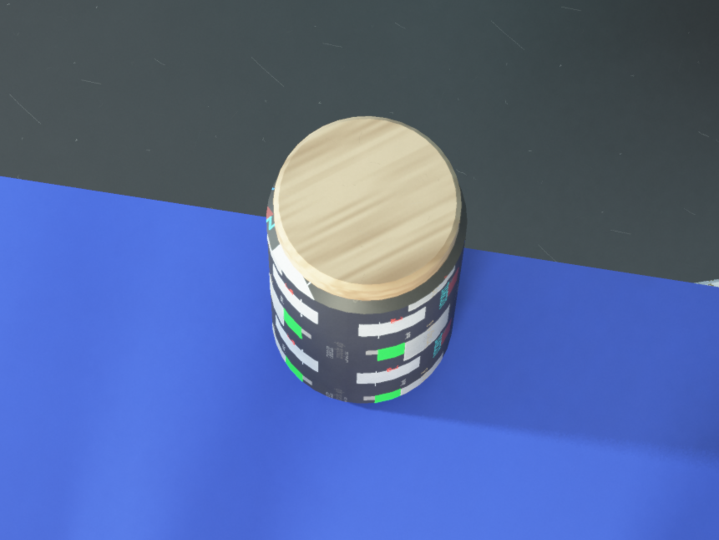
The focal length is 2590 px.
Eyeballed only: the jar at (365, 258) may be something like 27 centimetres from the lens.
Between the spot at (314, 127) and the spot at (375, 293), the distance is 99 centimetres.
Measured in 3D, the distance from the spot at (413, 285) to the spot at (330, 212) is 4 centimetres.
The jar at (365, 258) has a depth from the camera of 102 centimetres.
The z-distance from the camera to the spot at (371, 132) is 103 centimetres.
